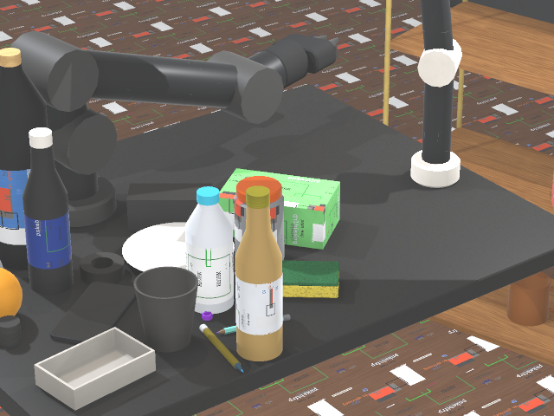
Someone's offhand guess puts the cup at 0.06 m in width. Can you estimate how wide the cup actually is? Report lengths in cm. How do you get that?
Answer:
Depth: about 221.1 cm
Endpoints: (138, 305), (194, 312)
Size in the image = sqrt((194 - 138)^2 + (312 - 305)^2) = 56 px
Focal length: about 1720 px
Physical size = depth * size in the image / focal length = 221.1 * 56 / 1720 = 7.2 cm
